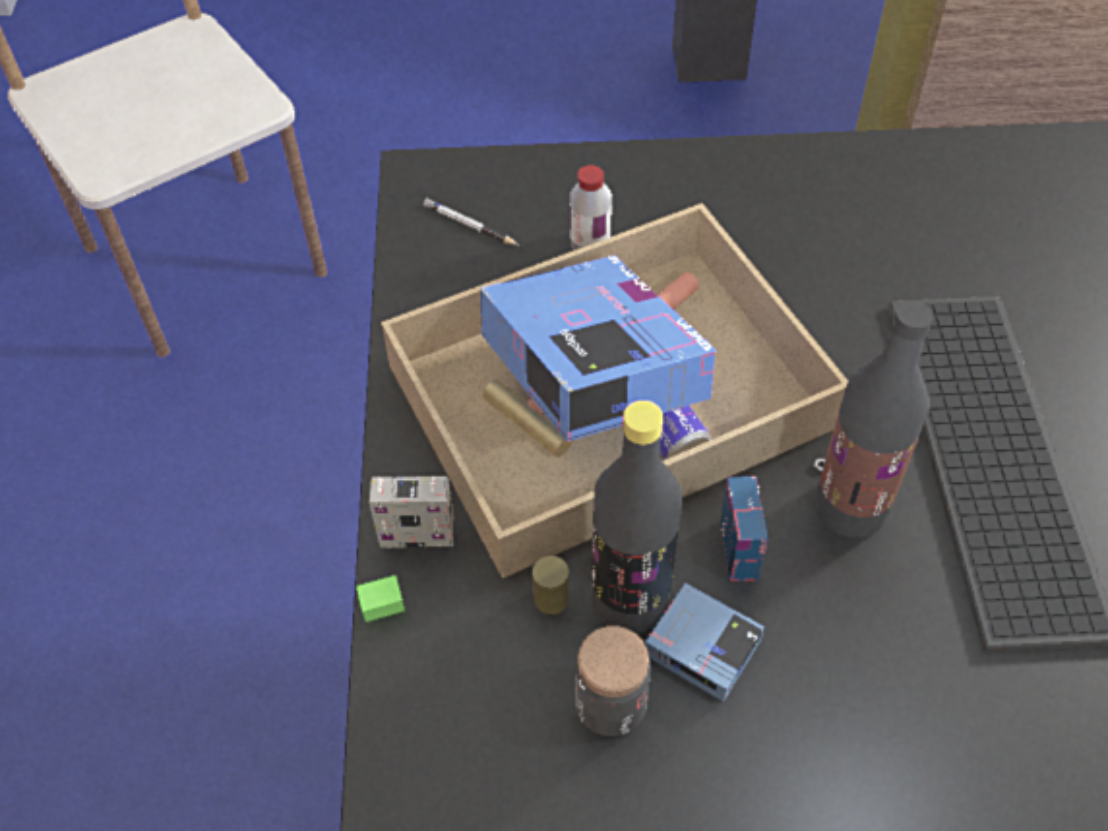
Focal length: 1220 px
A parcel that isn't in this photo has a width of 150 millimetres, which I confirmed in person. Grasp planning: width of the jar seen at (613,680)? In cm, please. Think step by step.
Depth ~ 103.9 cm
Endpoints: (576, 680), (647, 680)
Size in the image = 647 - 576 = 71 px
Physical size = depth * size in the image / focal length = 103.9 * 71 / 1220 = 6.0 cm
